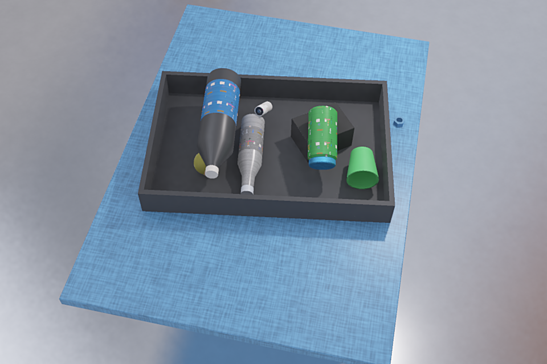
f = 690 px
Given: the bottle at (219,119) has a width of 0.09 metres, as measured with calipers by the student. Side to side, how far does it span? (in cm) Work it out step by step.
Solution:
Actual size = 9.0 cm (your figure)
So the width is 9.0 cm.
